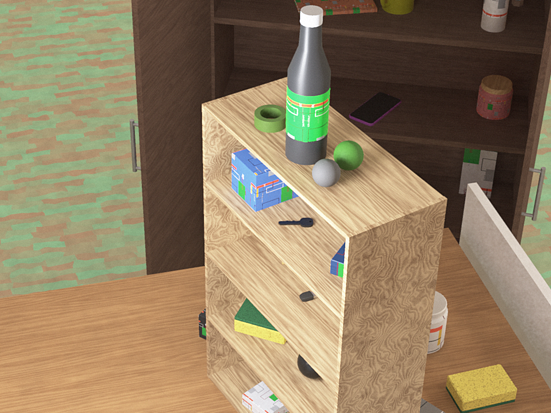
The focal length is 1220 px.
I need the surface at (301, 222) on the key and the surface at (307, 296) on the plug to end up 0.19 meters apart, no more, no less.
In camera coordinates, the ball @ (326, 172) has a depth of 1.67 meters.
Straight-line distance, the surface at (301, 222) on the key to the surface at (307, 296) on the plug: 0.14 meters.
